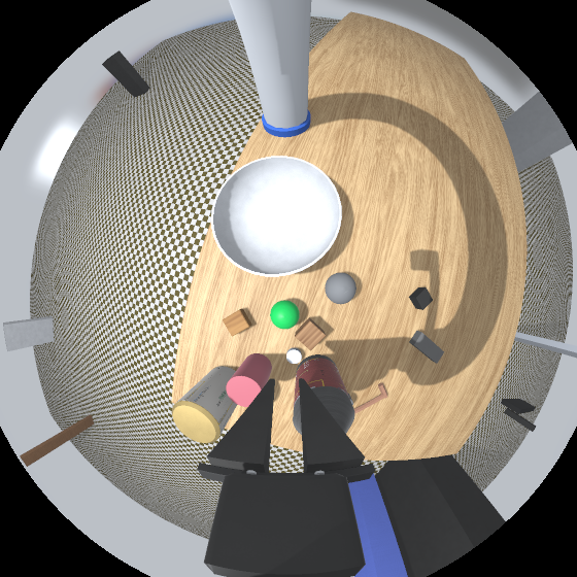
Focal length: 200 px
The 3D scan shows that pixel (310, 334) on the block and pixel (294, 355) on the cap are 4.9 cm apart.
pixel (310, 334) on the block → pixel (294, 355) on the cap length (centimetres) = 4.9
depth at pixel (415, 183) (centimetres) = 27.9
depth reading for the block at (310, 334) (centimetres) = 26.5
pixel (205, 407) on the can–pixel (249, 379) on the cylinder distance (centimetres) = 6.4
